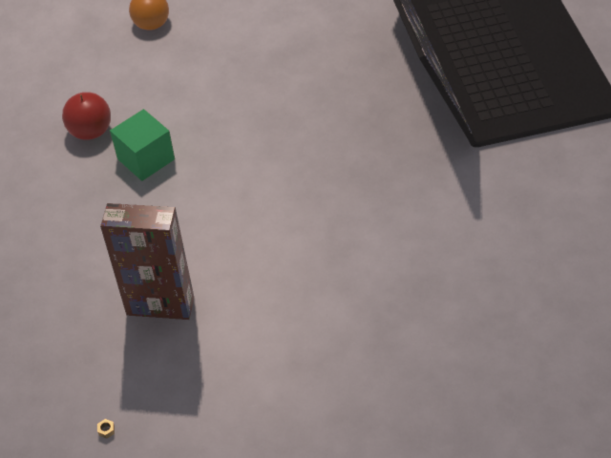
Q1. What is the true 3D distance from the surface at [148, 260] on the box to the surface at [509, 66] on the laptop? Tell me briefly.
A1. Roughly 0.67 m.

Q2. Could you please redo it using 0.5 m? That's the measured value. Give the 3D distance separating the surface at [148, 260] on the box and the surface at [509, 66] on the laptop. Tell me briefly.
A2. From what you told me, 0.5 m.

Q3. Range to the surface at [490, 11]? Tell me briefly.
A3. 1.42 m.

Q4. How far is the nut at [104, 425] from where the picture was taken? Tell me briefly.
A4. The camera is 1.1 m from the nut at [104, 425].

